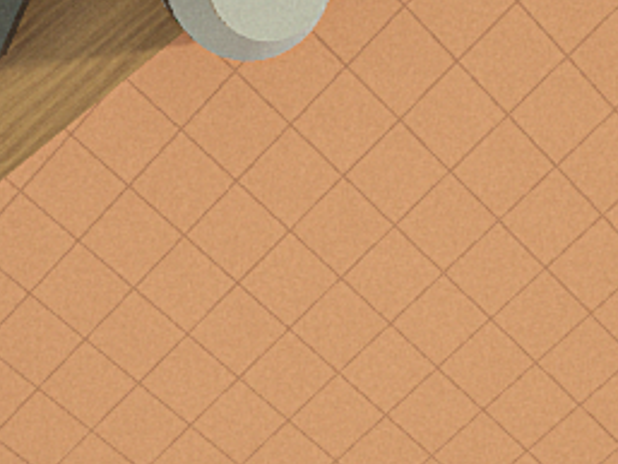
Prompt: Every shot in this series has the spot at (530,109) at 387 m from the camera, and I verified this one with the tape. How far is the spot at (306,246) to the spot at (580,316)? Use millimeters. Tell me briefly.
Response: roughly 121 mm

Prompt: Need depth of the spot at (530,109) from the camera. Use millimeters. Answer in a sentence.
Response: About 387 mm, going by the photo. Is 387 m a typo?

